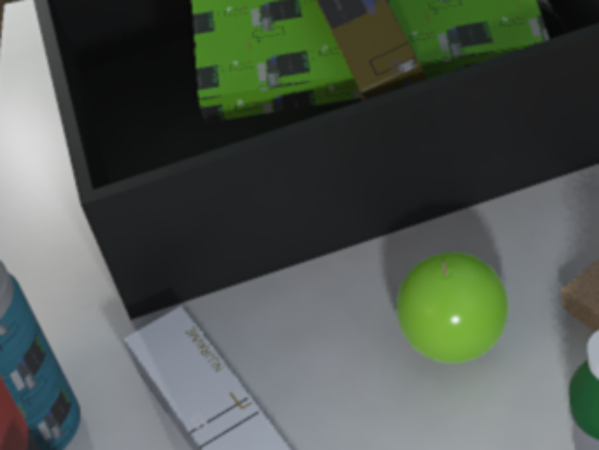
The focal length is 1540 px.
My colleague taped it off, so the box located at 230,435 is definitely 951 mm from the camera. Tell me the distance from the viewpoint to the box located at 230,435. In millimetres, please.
951 mm.

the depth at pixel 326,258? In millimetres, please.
1087 mm.

